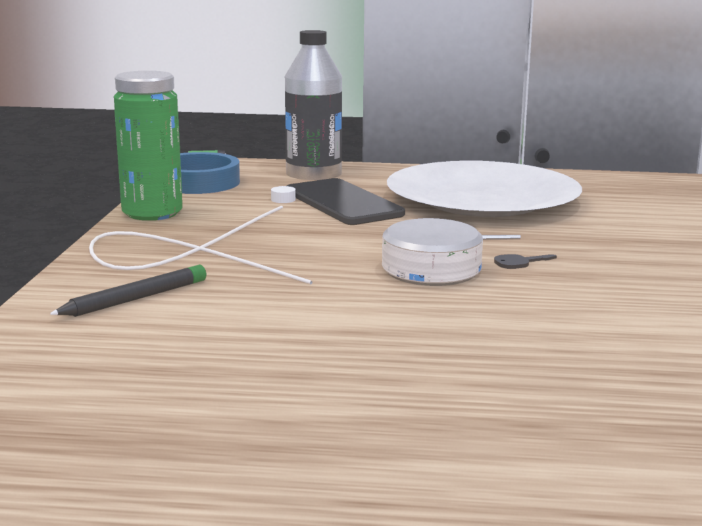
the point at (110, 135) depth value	510.4 cm
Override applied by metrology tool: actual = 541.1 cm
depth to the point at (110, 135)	541.1 cm
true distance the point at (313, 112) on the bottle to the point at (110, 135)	439.4 cm
